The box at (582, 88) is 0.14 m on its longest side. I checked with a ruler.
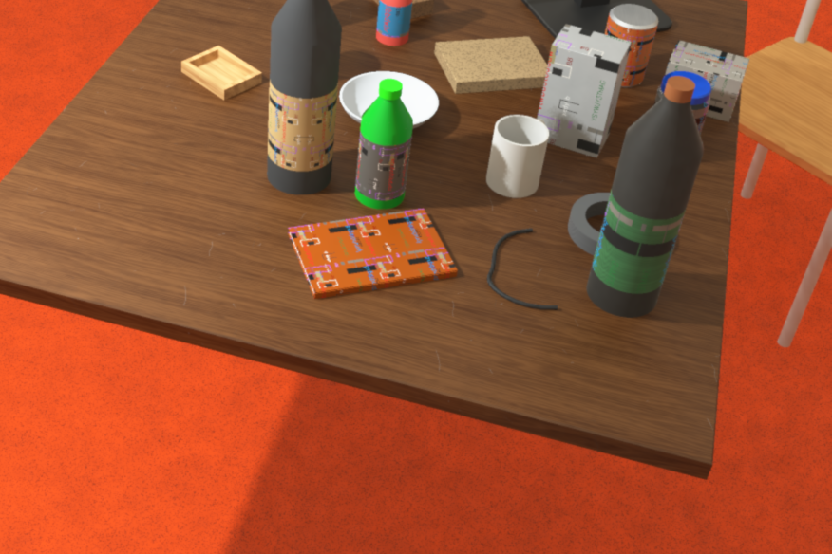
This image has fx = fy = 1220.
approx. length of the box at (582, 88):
0.14 m
